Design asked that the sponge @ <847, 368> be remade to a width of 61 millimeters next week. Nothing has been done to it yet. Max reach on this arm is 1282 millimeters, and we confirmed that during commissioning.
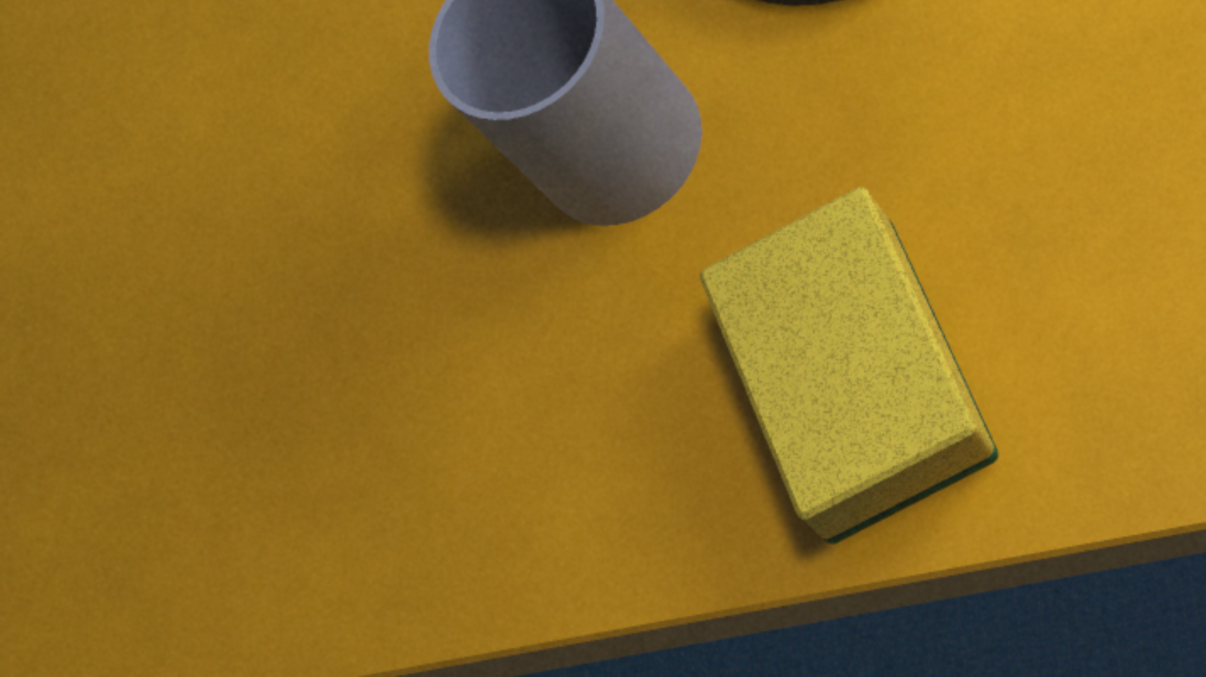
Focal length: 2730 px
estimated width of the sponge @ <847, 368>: 75 millimeters
